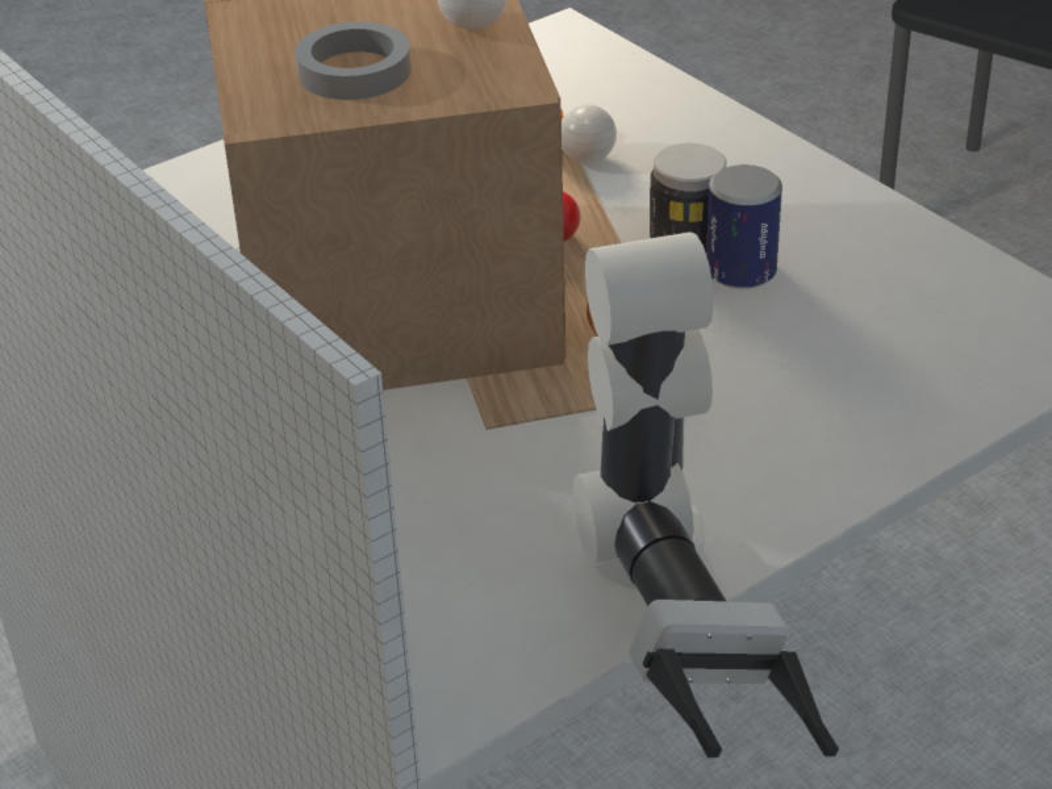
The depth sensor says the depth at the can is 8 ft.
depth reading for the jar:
8 ft
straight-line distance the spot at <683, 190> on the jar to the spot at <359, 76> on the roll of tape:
2 ft
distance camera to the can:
8 ft
